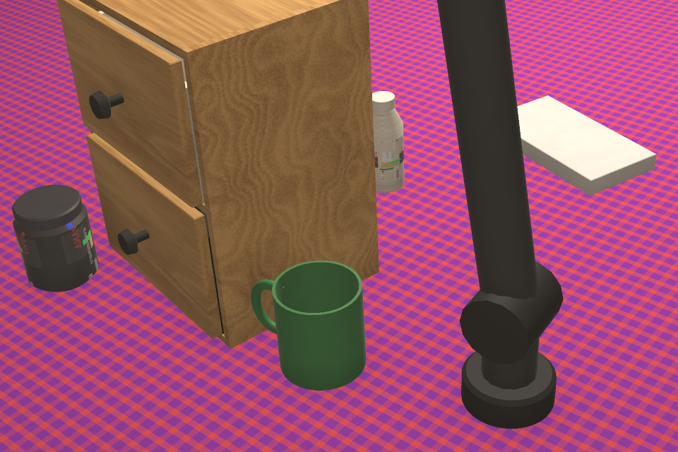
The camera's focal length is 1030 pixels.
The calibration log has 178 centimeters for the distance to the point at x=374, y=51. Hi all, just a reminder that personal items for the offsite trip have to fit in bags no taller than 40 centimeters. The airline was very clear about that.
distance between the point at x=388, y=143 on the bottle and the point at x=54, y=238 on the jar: 44 centimeters
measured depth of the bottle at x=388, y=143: 135 centimeters
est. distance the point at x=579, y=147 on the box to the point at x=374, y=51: 49 centimeters
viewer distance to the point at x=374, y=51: 178 centimeters
